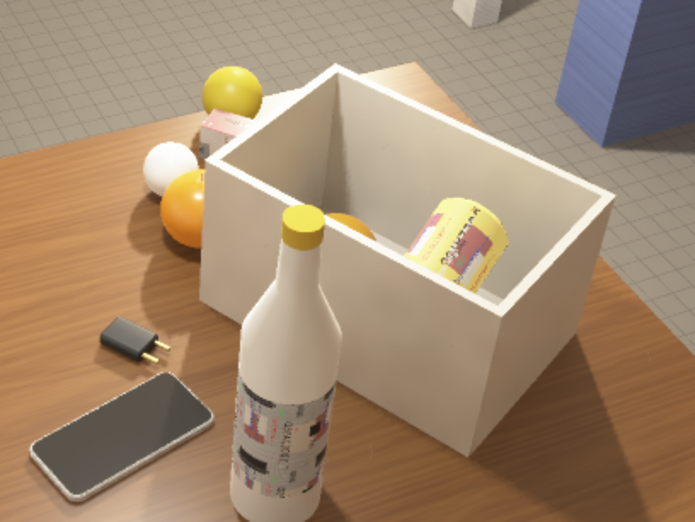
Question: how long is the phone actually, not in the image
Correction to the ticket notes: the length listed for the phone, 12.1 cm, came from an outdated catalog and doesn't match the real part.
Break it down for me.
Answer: Distance from the camera ≈ 121.8 cm
Endpoints: (49, 476), (192, 394)
Span in pixels = √((192 - 49)² + (476 - 394)²) = 165 px
Focal length ≈ 1420 px
Actual span = distance from the camera × span in pixels / focal length = 121.8 × 165 / 1420 = 14.2 cm
